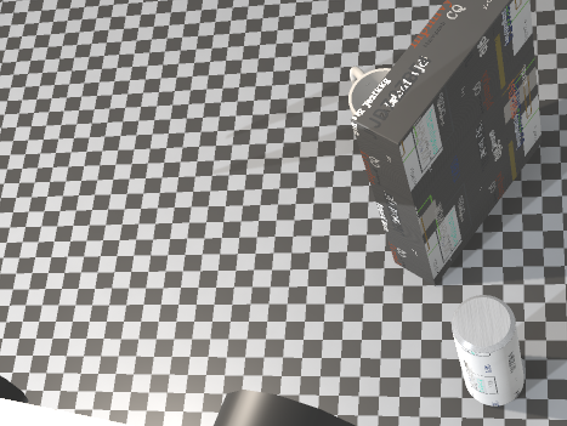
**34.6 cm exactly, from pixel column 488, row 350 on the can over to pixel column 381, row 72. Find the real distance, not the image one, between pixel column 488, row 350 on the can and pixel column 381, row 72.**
34.6 cm

